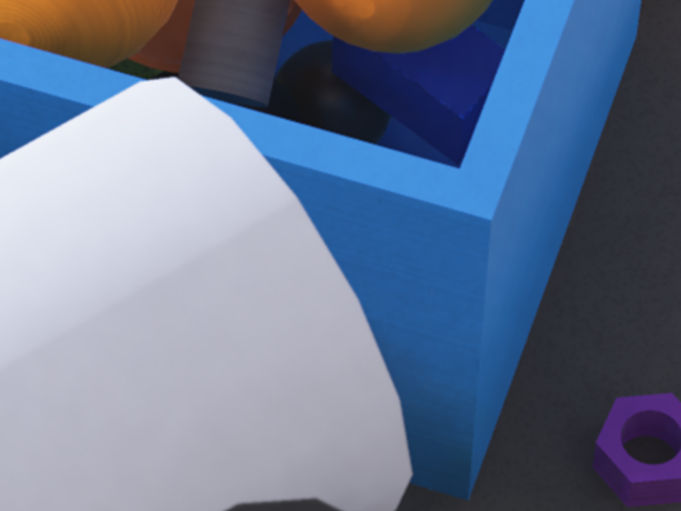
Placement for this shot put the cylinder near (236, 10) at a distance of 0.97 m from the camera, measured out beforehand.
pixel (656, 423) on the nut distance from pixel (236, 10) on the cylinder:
0.17 m
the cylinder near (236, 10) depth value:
0.97 m
